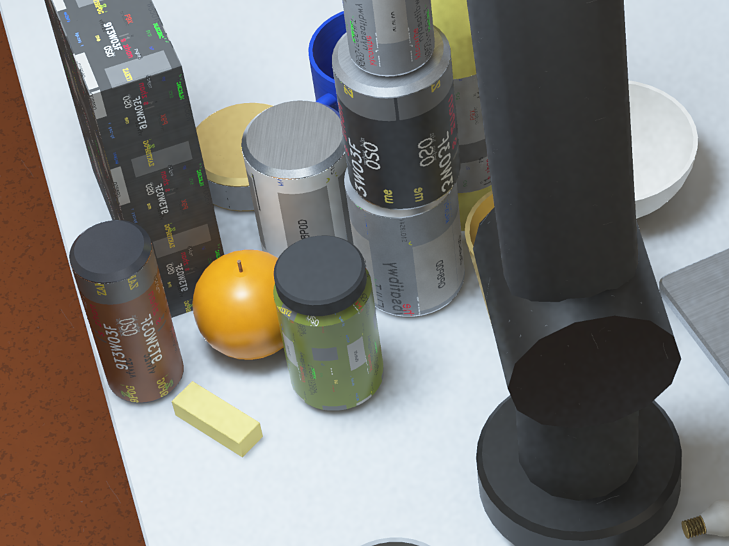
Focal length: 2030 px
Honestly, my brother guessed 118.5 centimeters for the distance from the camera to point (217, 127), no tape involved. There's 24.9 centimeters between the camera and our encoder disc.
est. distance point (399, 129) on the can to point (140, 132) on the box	16.7 centimeters
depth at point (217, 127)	149 centimeters
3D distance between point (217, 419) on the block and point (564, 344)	31.7 centimeters
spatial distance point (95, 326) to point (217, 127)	23.3 centimeters
